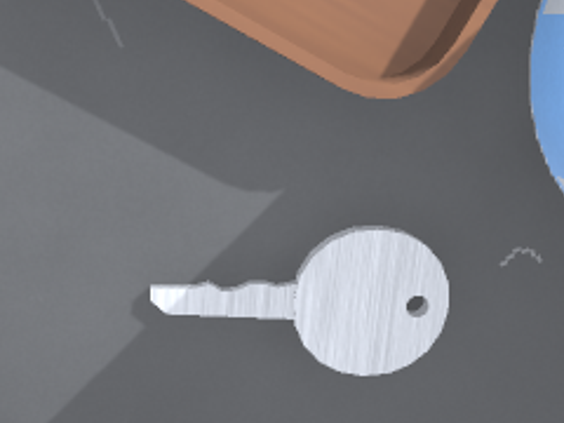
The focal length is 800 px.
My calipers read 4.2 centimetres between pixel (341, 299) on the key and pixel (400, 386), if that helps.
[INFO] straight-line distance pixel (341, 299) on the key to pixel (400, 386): 4.2 centimetres
